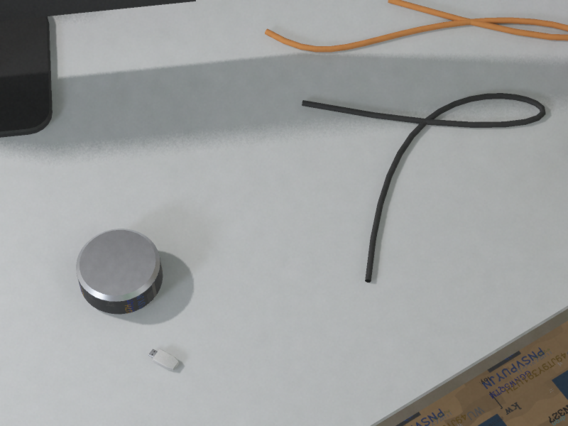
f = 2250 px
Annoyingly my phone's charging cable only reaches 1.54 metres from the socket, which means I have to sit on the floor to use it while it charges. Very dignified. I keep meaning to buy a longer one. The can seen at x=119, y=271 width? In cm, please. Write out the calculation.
Depth ≈ 225.3 cm
Opposite edges: (79, 281), (159, 261)
Span in pixels = √((159 - 79)² + (281 - 261)²) = 82 px
Real span = depth × span in pixels / focal length = 225.3 × 82 / 2250 = 8.2 cm
